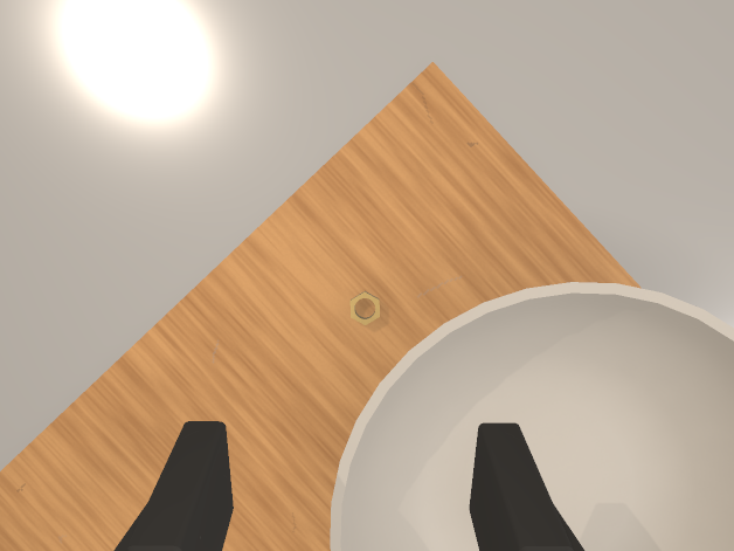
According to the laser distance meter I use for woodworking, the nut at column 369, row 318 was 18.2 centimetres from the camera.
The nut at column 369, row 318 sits 18.2 centimetres from the camera.
